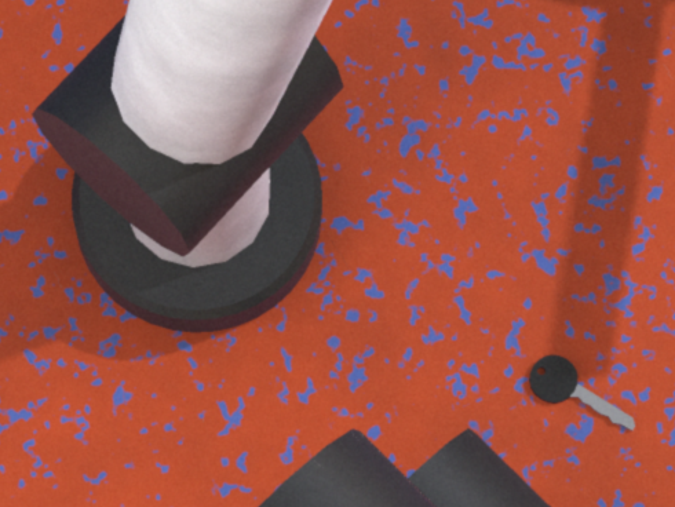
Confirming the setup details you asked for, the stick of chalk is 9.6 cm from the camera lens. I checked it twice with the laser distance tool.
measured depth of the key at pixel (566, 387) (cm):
158
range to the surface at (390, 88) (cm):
161.9
